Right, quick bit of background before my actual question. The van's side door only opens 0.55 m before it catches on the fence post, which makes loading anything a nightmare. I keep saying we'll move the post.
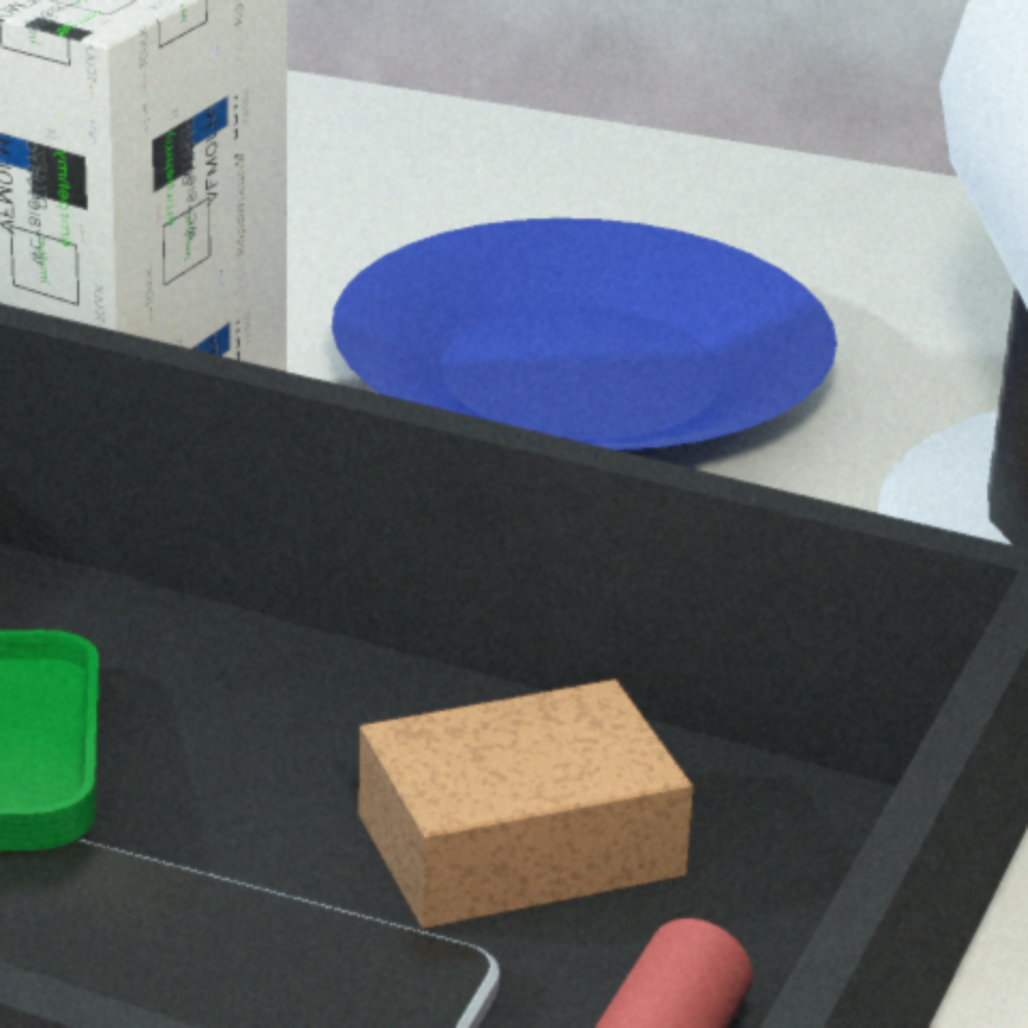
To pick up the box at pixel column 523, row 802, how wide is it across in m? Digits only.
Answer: 0.054
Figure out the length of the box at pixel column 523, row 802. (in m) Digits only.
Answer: 0.078
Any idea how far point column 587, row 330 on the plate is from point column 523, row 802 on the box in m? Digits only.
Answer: 0.308
